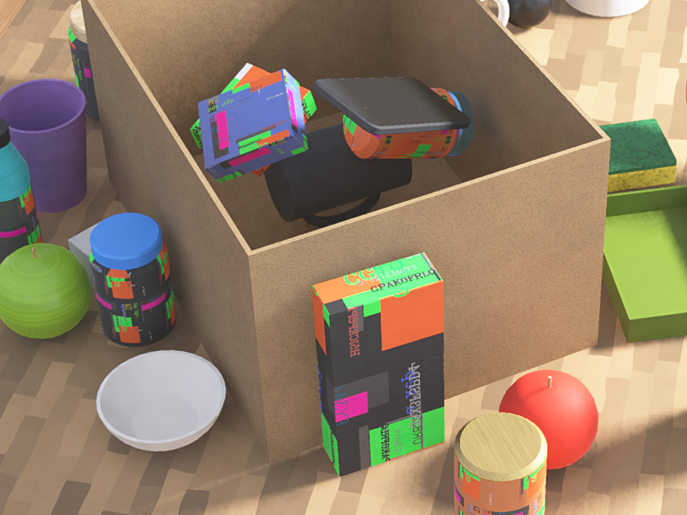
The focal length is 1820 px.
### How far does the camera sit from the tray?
1.61 m

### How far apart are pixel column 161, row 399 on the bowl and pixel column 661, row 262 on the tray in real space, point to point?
0.46 m

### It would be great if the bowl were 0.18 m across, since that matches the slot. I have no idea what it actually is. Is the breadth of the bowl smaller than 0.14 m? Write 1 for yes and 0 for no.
1

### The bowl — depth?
1.49 m

